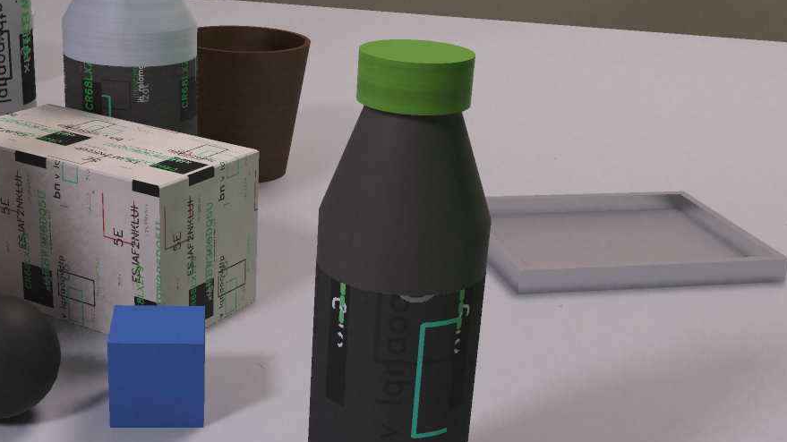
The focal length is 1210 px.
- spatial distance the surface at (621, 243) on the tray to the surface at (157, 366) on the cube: 29 cm
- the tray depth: 60.8 cm
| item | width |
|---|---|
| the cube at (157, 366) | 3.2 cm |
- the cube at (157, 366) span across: 3.2 cm
